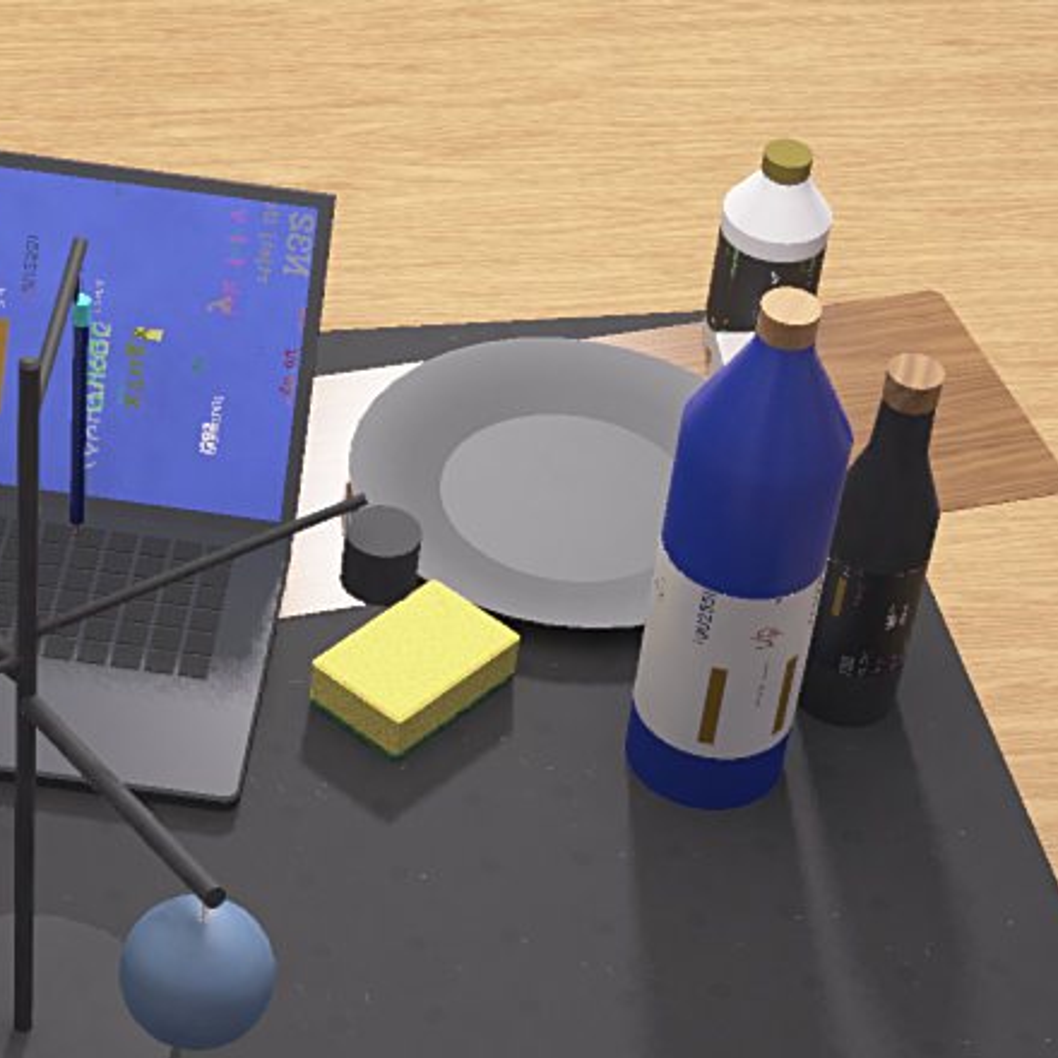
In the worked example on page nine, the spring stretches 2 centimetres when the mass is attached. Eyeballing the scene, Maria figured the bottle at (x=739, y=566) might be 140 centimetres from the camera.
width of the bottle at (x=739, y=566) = 9 centimetres
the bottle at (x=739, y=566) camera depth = 181 centimetres
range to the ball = 148 centimetres
